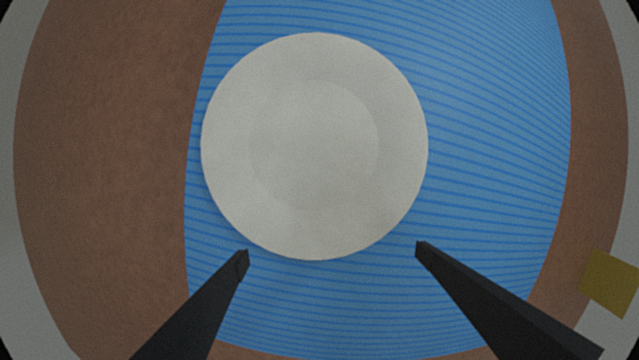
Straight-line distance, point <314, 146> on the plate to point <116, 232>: 56 inches.
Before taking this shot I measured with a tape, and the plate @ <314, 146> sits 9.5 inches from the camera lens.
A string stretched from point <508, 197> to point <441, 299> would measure 7.5 inches.
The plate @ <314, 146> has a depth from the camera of 9.5 inches.
